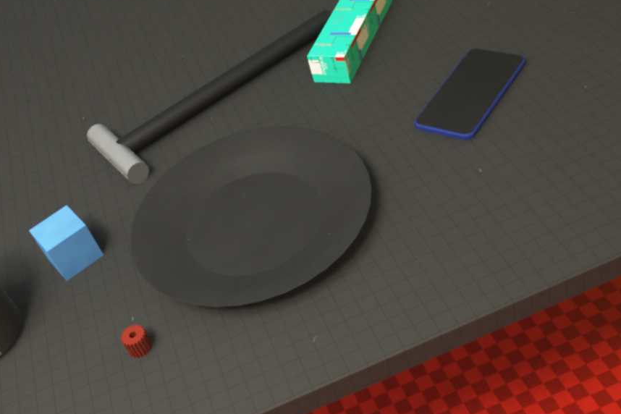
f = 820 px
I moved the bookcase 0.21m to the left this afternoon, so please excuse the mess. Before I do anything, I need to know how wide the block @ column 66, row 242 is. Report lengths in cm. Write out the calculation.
Depth: about 81.5 cm
Endpoints: (46, 256), (87, 228)
Size in the image = sqrt((87 - 46)^2 + (256 - 228)^2) = 50 px
Actual size = depth * size in the image / focal length = 81.5 * 50 / 820 = 5.0 cm
